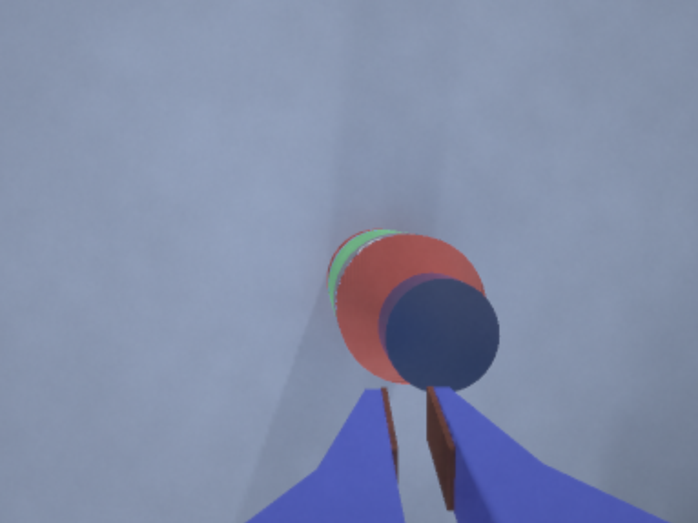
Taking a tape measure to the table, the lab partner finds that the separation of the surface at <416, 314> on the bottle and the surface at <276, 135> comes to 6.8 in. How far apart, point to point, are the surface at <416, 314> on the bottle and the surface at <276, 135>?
6.8 in
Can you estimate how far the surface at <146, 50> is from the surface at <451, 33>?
roughly 7 in
